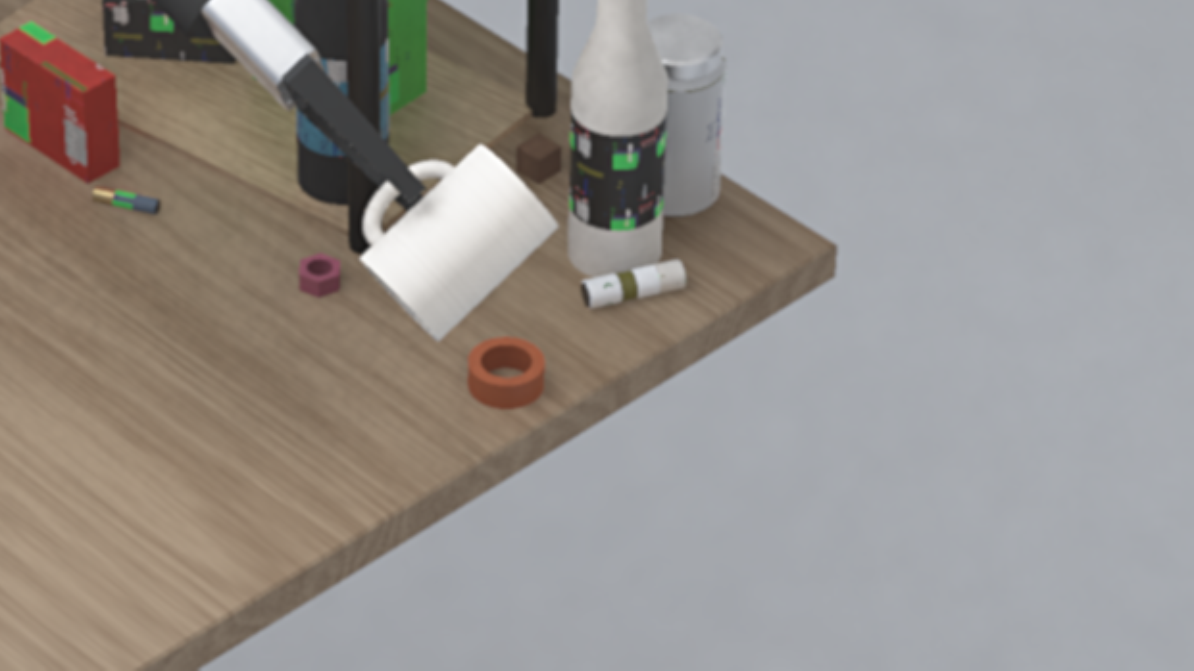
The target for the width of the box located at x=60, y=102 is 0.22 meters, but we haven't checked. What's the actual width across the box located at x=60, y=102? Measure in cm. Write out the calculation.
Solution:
Distance ~ 306.6 cm
Edge pixels: (0, 62), (118, 141)
Size in pixels = sqrt((118 - 0)**2 + (141 - 62)**2) = 142 px
Focal length ~ 4700 px
Actual size = distance * size in pixels / focal length = 306.6 * 142 / 4700 = 9.3 cm
